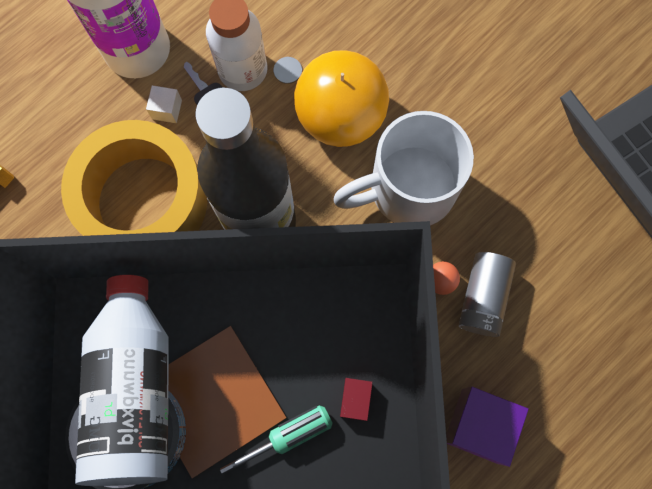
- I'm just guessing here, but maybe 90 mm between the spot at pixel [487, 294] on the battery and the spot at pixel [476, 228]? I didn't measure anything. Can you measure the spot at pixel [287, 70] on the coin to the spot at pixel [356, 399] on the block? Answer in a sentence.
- The vector from the spot at pixel [287, 70] on the coin to the spot at pixel [356, 399] on the block has a length of 291 mm.
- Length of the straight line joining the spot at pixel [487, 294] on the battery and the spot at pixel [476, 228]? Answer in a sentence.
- Measured point to point, the spot at pixel [487, 294] on the battery and the spot at pixel [476, 228] are 70 mm apart.
